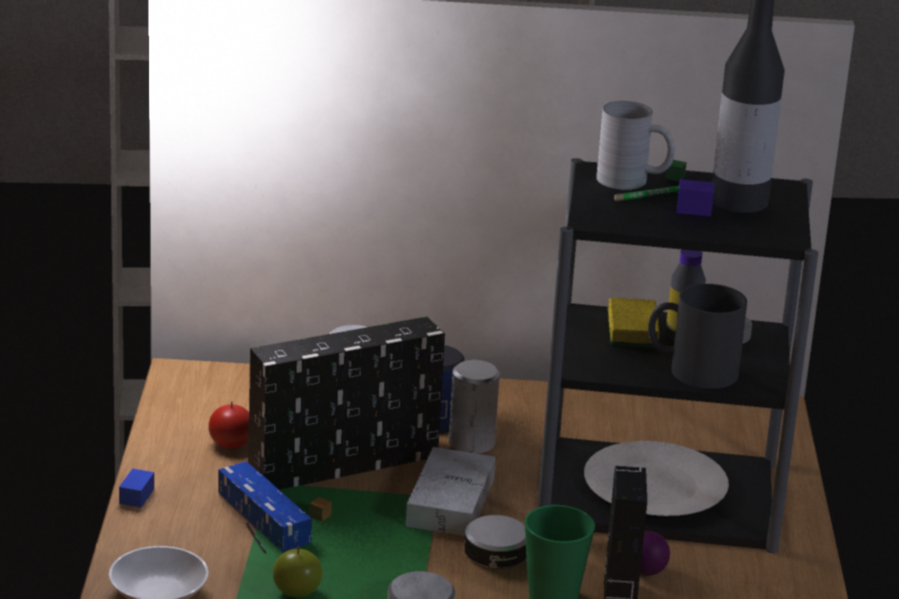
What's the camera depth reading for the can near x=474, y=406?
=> 3.3 metres.
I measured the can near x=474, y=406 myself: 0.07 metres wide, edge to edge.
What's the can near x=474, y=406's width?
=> 0.07 metres.
